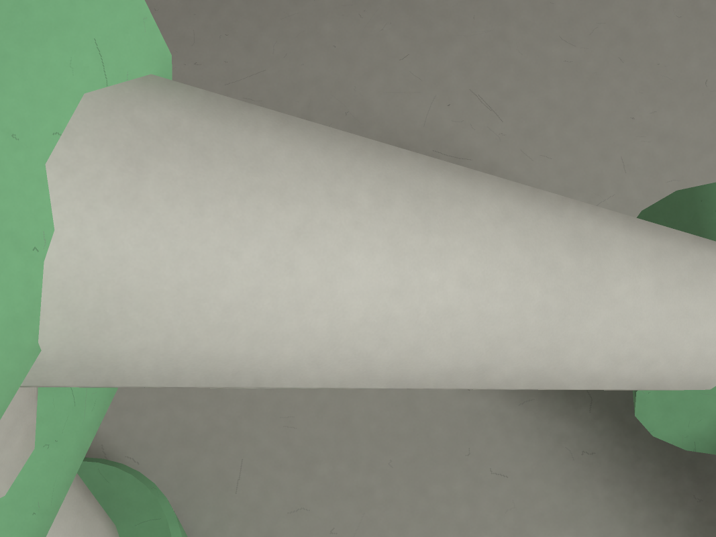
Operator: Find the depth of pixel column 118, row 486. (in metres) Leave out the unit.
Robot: 0.345
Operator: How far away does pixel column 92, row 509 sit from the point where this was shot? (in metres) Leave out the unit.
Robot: 0.29
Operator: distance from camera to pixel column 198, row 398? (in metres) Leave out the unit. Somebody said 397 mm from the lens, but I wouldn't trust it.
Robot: 0.417
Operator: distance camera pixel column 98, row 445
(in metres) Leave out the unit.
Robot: 0.399
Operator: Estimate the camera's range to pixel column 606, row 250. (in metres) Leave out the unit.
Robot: 0.221
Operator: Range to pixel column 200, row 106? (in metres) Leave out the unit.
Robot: 0.146
